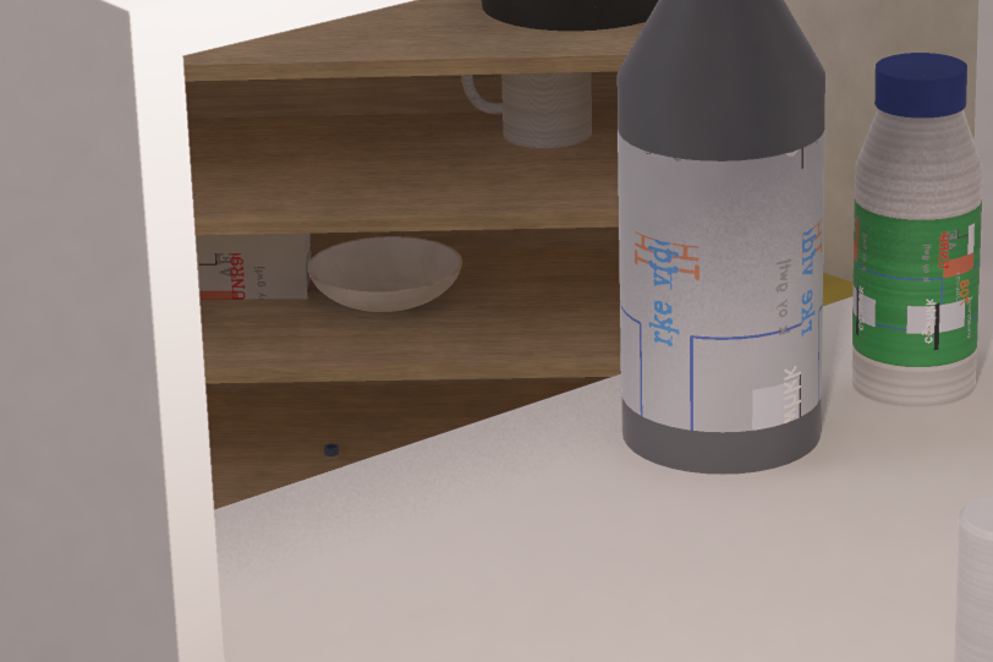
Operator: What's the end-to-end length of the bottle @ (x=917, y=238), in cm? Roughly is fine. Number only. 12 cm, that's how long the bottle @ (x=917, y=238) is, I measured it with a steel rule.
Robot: 12
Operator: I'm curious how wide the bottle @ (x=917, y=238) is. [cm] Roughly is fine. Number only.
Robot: 4
